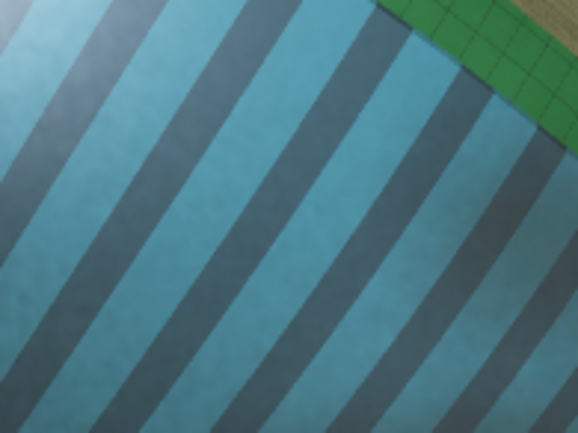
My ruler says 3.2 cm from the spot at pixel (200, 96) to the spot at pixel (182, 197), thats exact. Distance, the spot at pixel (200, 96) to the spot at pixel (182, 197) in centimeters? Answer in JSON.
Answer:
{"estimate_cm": 3.2}
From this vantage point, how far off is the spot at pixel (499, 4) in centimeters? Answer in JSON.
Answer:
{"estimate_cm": 99.9}
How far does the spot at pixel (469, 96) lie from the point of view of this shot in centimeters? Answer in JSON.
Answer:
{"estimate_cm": 27.6}
